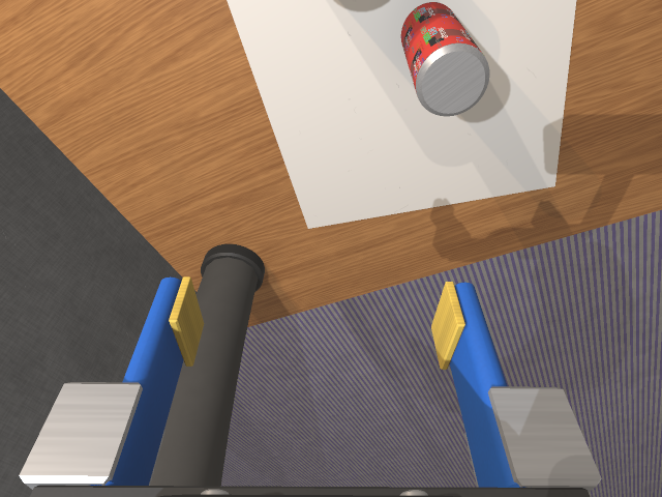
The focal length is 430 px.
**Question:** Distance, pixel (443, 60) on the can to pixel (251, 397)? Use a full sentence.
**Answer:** Measured in 3D, the distance from pixel (443, 60) on the can to pixel (251, 397) is 86.4 in.

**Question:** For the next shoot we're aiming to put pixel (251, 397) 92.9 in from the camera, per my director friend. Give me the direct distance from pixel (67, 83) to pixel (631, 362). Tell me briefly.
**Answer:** The Euclidean distance from pixel (67, 83) to pixel (631, 362) measures 90.4 in.

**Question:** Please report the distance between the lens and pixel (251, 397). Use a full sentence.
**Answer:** Relative to the camera, pixel (251, 397) sits at a depth of 88 in.

